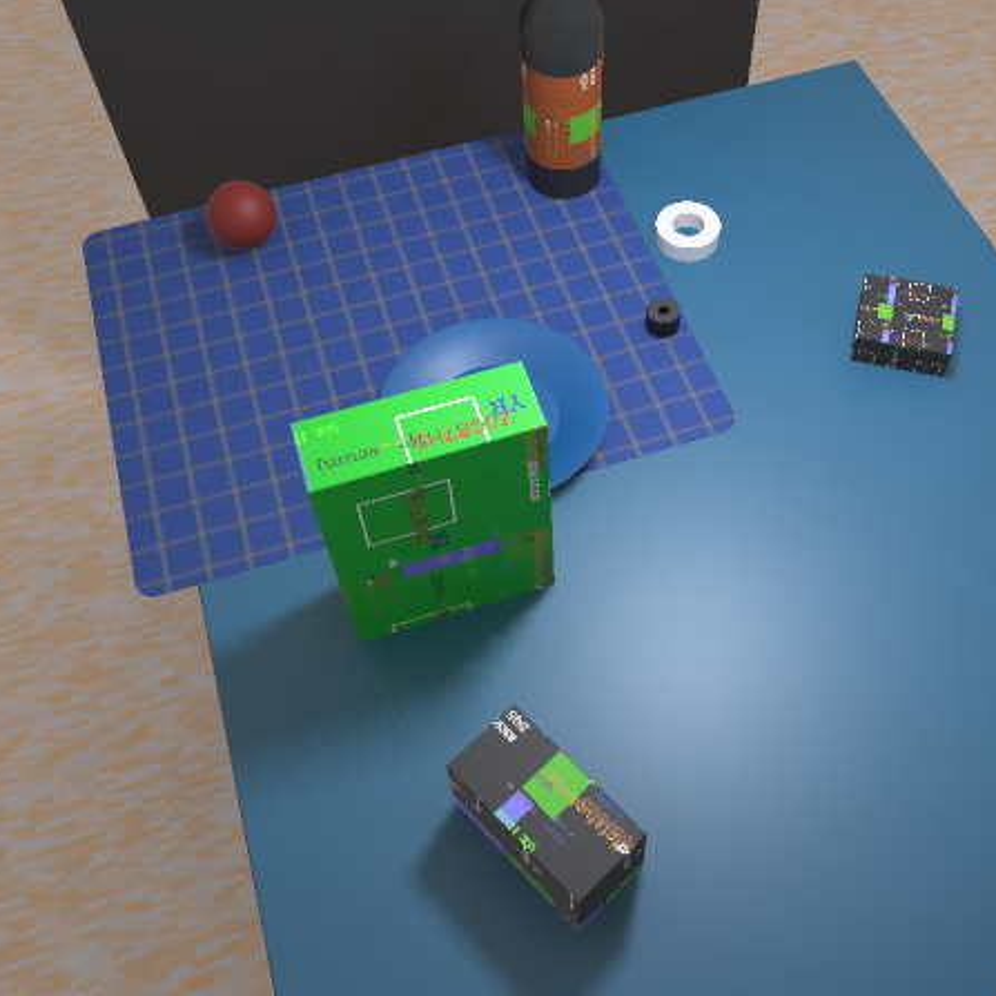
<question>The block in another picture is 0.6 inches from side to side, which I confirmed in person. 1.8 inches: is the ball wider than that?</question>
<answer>yes</answer>
